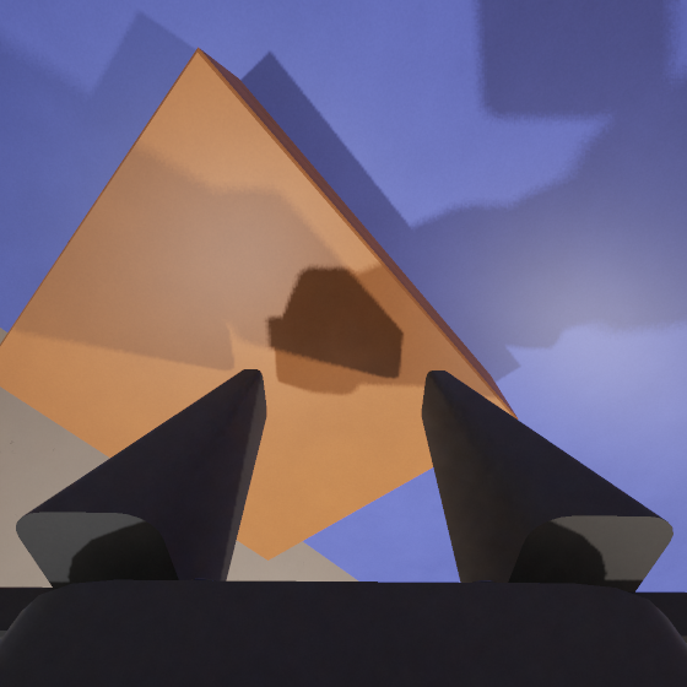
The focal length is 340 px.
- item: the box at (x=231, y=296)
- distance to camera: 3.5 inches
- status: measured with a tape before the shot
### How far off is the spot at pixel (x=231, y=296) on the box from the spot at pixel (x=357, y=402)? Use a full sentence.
Between the spot at pixel (x=231, y=296) on the box and the spot at pixel (x=357, y=402), the distance is 1.9 inches.

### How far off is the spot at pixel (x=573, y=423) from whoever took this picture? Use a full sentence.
The spot at pixel (x=573, y=423) has a depth from the camera of 5.3 inches.

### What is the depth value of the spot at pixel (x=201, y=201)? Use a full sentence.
The distance between the lens and the spot at pixel (x=201, y=201) is 3.1 inches.

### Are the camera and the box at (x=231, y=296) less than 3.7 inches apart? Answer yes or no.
yes

